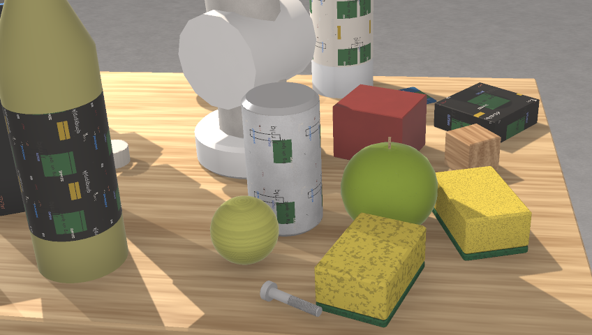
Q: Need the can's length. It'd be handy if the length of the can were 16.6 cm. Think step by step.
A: Depth ≈ 70.6 cm
Opposite edges: (279, 82), (284, 235)
Size in pixels = √((284 − 279)² + (235 − 82)²) = 153 px
Focal length ≈ 820 px
True size = depth × size in pixels ÷ focal length = 70.6 × 153 ÷ 820 = 13.2 cm
